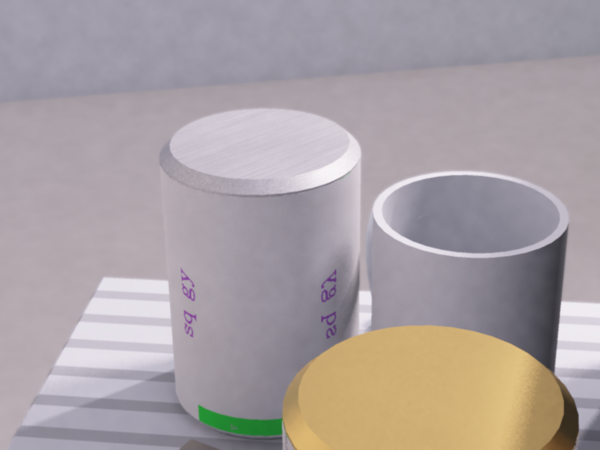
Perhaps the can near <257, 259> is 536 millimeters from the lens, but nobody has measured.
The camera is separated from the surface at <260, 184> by 424 millimeters.
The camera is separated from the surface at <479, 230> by 463 millimeters.
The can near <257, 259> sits 434 millimeters from the camera.
